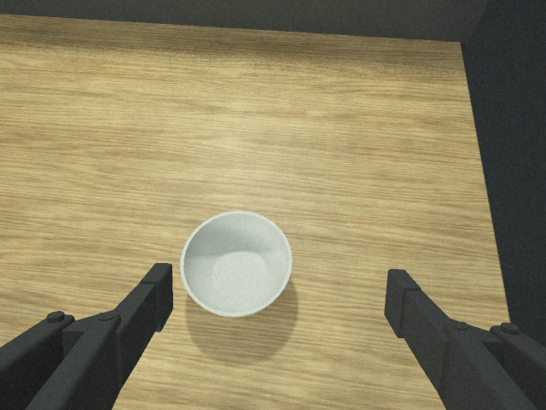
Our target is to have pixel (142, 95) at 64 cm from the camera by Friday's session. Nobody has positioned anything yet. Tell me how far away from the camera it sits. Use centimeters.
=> approximately 51.6 cm
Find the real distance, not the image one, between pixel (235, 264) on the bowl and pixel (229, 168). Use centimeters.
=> approximately 11.9 cm
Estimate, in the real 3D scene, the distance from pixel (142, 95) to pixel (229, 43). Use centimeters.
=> approximately 14.6 cm
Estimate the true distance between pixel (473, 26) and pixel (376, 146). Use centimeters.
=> approximately 23.6 cm
